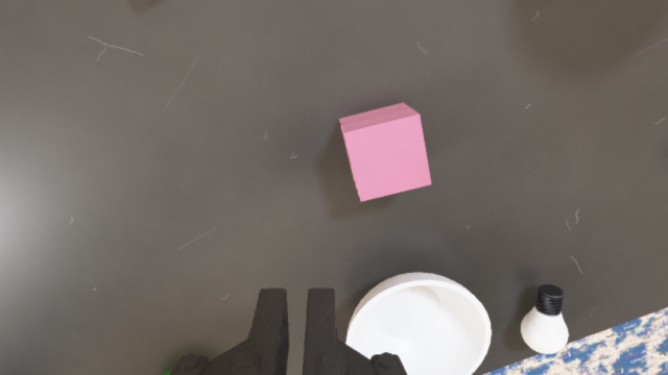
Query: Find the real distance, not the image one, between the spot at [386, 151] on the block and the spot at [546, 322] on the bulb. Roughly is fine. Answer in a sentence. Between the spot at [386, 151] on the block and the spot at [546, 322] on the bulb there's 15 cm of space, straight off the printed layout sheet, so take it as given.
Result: You said it's 15 cm.
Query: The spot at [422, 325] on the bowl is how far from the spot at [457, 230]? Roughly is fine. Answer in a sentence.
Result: I get 7 cm.
